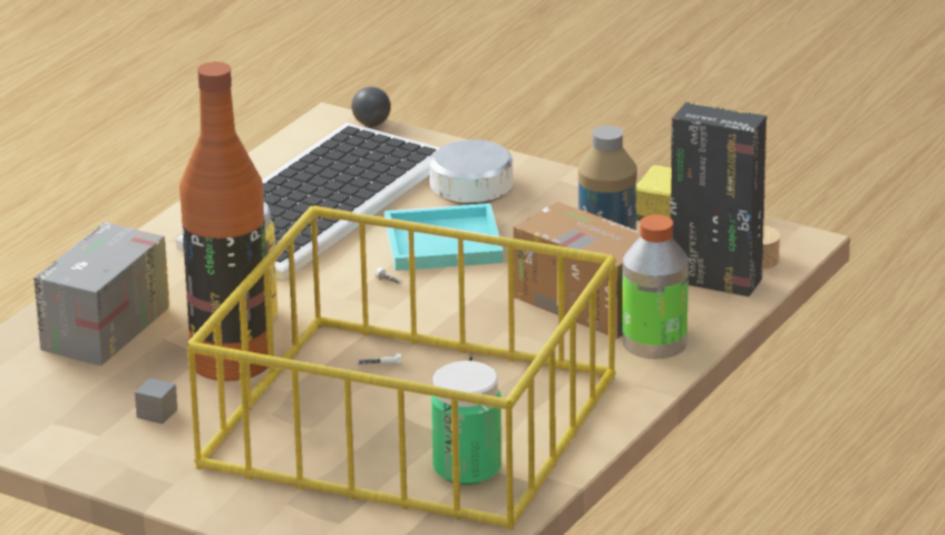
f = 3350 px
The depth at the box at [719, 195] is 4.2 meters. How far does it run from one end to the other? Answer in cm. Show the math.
Distance from the camera ≈ 420.0 cm (given)
Edge pixels: (714, 290), (719, 107)
Apparent size = √((719 - 714)² + (290 - 107)²) = 183 px
True size = distance from the camera × apparent size / focal length = 420.0 × 183 / 3350 = 22.9 cm
